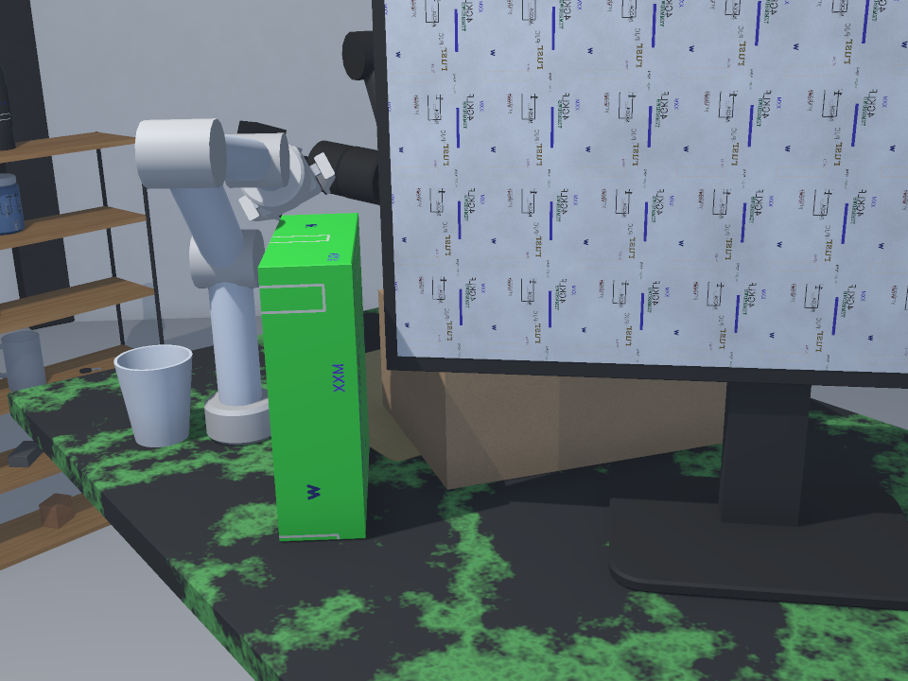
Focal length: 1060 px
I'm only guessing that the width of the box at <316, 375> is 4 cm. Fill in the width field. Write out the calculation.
Depth ≈ 77.0 cm
Edge pixels: (267, 379), (365, 374)
Apparent size = √((365 − 267)² + (379 − 374)²) = 98 px
Real size = depth × apparent size ÷ focal length = 77.0 × 98 ÷ 1060 = 7.1 cm
